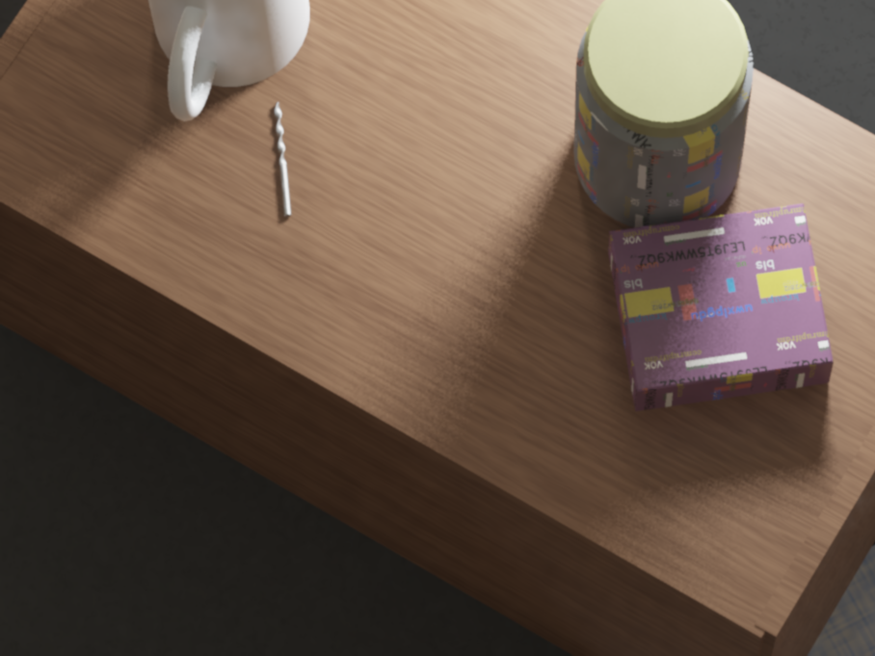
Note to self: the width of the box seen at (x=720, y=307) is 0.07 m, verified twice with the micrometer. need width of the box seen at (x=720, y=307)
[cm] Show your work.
Physical span = 7.0 cm (from the question)
Answer: 7.0 cm
